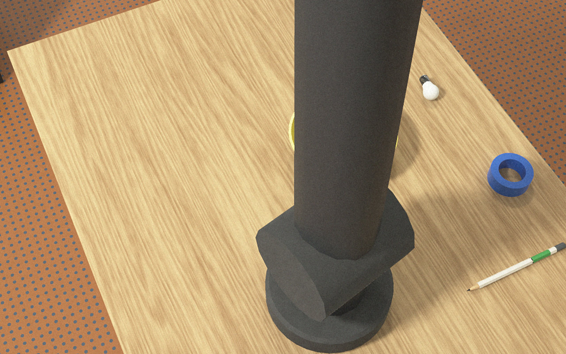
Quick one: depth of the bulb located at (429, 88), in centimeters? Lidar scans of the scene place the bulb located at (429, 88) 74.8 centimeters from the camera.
74.8 centimeters.
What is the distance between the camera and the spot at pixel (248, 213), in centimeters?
68.9 centimeters.
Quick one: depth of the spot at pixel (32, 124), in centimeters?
140.8 centimeters.
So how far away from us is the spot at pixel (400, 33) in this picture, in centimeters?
35.5 centimeters.
